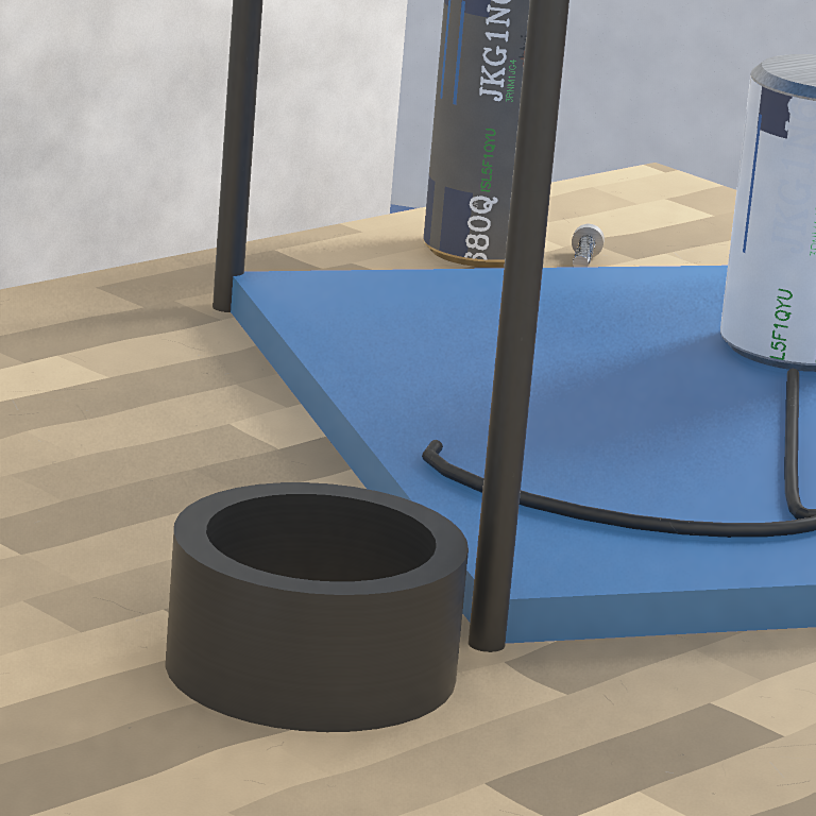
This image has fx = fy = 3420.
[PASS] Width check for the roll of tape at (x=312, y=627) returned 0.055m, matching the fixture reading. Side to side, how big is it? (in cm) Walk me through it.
Real size ≈ 5.5 cm, as given
No estimate is needed, so the answer is 5.5 cm.
